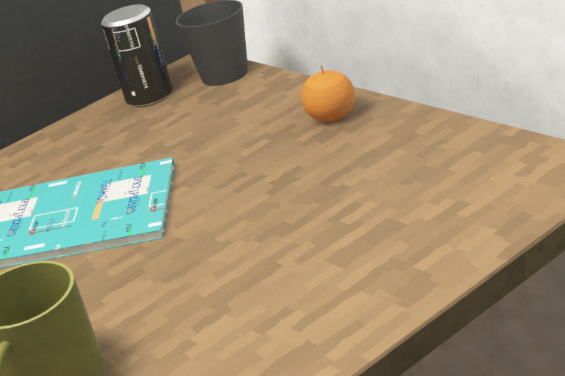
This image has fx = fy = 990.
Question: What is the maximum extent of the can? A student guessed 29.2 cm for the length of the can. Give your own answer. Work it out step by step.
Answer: Distance from the camera ≈ 128.9 cm
Endpoints: (123, 7), (151, 104)
Span in the image = √((151 - 123)² + (104 - 7)²) = 101 px
Actual span = distance from the camera · span in the image / focal length = 128.9 · 101 / 990 = 13.2 cm
